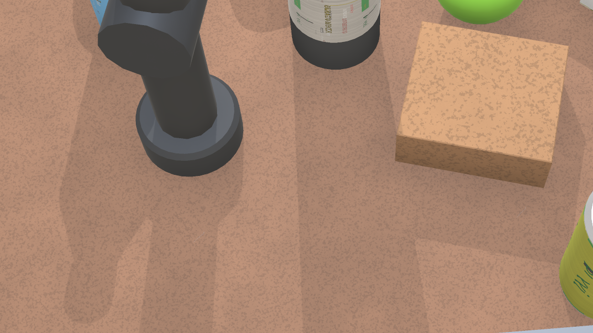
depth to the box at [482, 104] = 81.6 cm
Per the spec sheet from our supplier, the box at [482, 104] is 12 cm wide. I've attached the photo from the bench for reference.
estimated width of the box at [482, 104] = 12 cm
